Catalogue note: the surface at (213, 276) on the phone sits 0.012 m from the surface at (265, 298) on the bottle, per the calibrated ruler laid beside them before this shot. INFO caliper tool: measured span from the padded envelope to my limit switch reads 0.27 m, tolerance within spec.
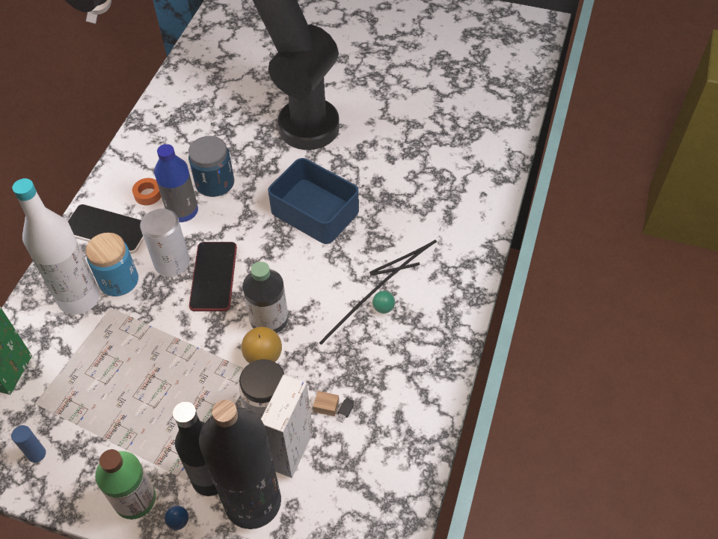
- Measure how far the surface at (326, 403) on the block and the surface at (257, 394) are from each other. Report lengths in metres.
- 0.15 m
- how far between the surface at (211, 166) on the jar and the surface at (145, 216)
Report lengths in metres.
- 0.18 m
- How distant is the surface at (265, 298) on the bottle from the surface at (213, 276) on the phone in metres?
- 0.012 m can't be right. It looks like about 0.19 m.
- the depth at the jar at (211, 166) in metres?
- 1.59 m
